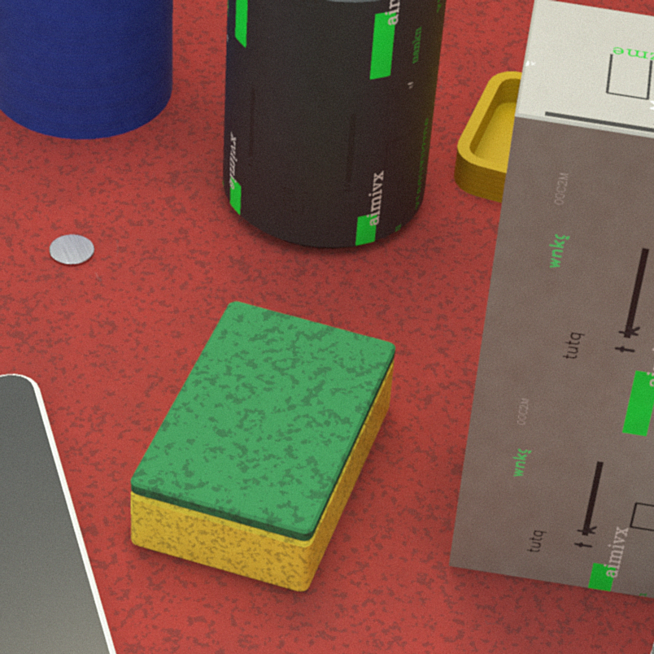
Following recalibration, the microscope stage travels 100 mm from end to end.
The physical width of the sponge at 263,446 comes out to 72 mm.
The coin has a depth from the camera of 853 mm.
